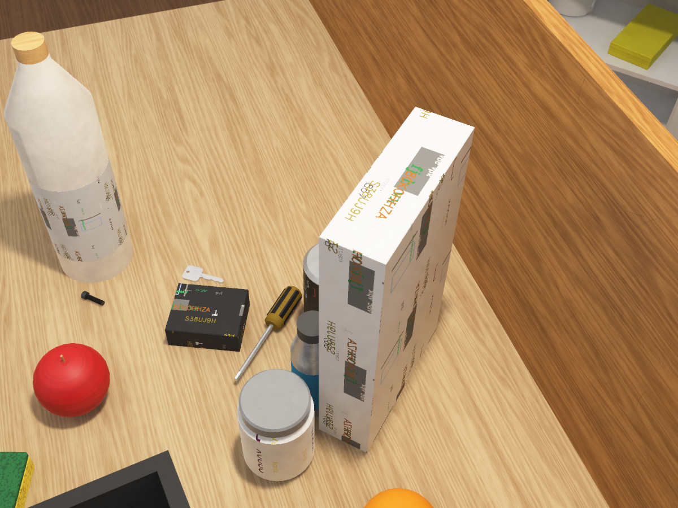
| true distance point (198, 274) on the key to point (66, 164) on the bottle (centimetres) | 22 |
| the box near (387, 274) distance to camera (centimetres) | 61 |
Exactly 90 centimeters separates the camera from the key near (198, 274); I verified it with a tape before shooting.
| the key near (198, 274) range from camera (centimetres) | 90 |
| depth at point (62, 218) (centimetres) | 81 |
